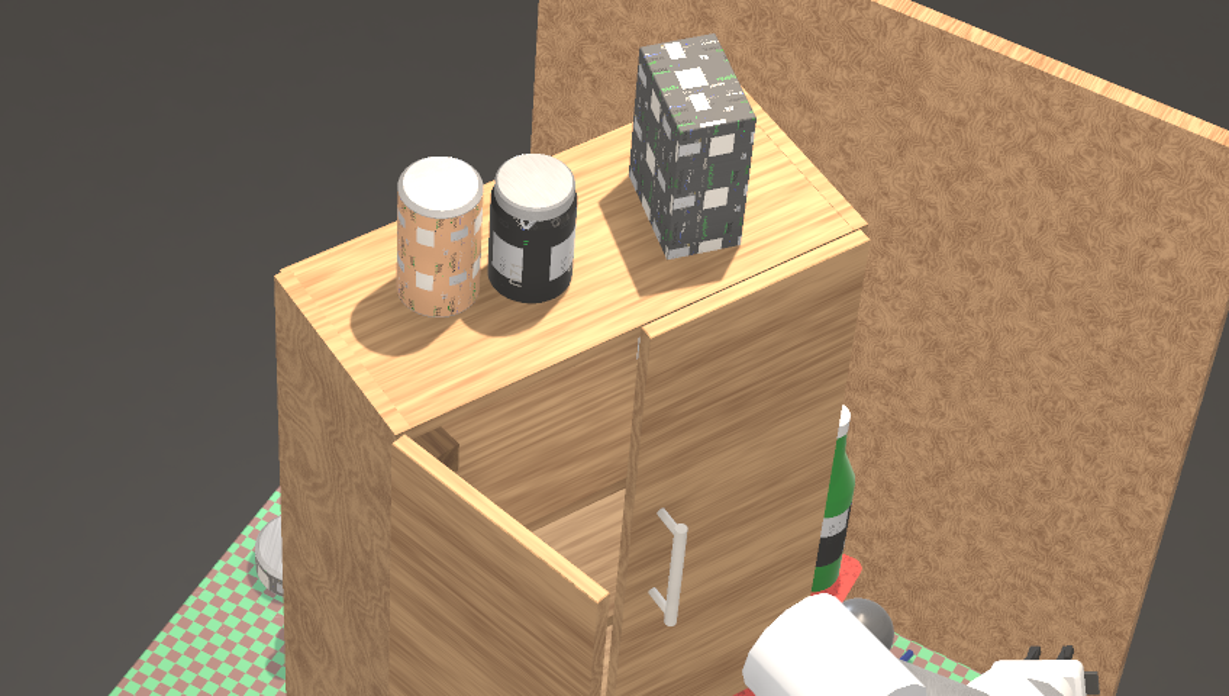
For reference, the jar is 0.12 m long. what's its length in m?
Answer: 0.12 m
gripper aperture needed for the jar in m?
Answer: 0.07 m
